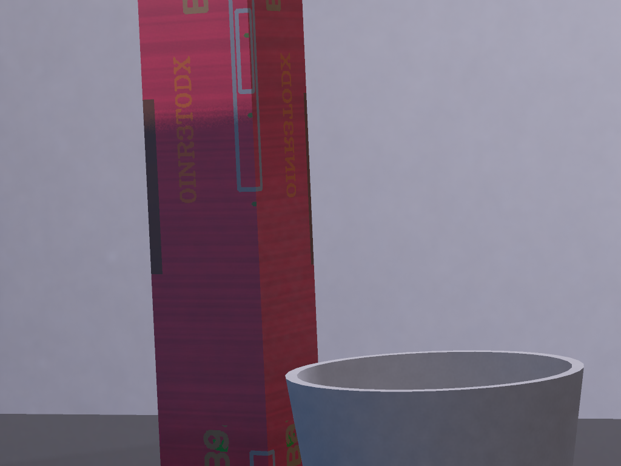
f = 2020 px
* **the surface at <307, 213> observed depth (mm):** 727
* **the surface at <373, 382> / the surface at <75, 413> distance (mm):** 2903
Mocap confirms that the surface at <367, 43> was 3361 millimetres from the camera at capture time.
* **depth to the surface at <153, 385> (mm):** 3577
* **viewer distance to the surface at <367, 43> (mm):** 3361
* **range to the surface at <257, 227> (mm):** 743
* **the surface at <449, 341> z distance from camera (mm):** 3342
